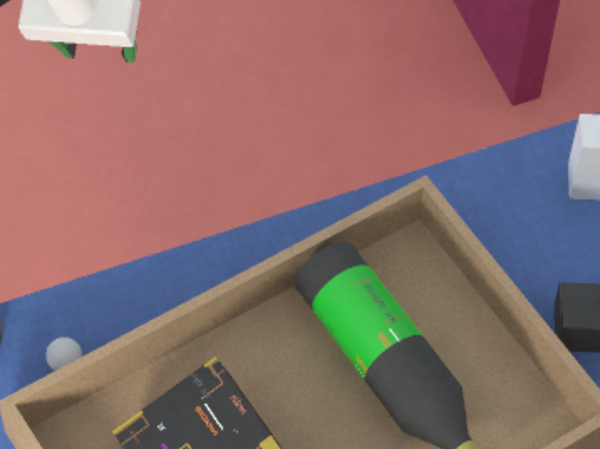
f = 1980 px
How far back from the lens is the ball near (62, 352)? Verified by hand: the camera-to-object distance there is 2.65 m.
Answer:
Measured from the camera, the ball near (62, 352) is 2.65 m away.
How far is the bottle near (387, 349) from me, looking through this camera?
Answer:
The distance between the lens and the bottle near (387, 349) is 2.6 m.
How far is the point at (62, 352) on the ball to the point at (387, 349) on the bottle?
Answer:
A string stretched from the point at (62, 352) on the ball to the point at (387, 349) on the bottle would measure 0.43 m.
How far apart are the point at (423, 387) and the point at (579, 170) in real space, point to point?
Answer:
Measured point to point, the point at (423, 387) and the point at (579, 170) are 0.44 m apart.
